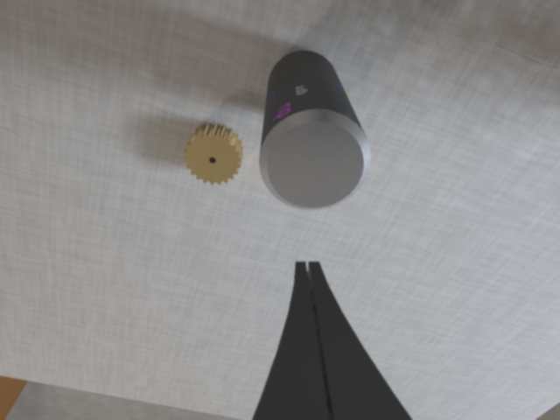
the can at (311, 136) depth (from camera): 16.6 centimetres
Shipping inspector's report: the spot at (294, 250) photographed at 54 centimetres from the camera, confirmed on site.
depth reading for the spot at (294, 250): 54 centimetres
